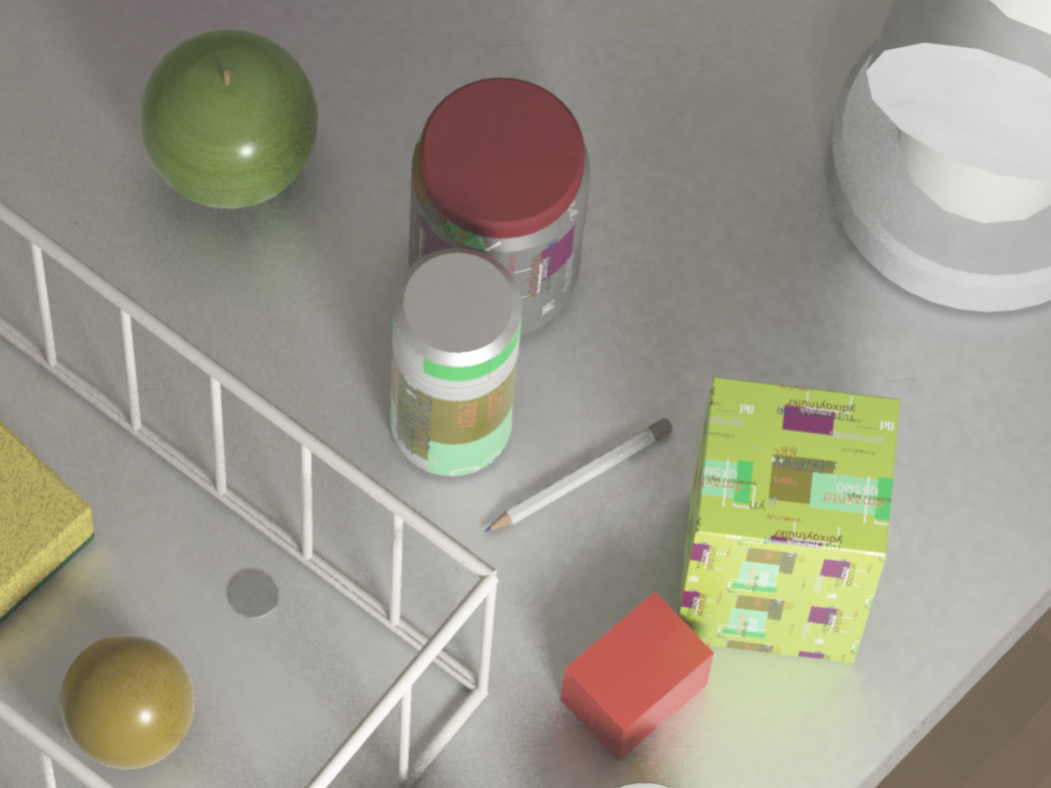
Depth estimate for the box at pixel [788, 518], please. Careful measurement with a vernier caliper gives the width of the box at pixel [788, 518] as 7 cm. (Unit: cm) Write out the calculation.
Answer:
Actual size: about 7.0 cm, as given
Opposite edges: (688, 508), (887, 532)
Size in pixels = sqrt((887 - 688)^2 + (532 - 508)^2) = 200 px
Focal length: about 4880 px
Distance = focal length * actual size / size in pixels = 4880 * 7.0 / 200 = 170.8 cm
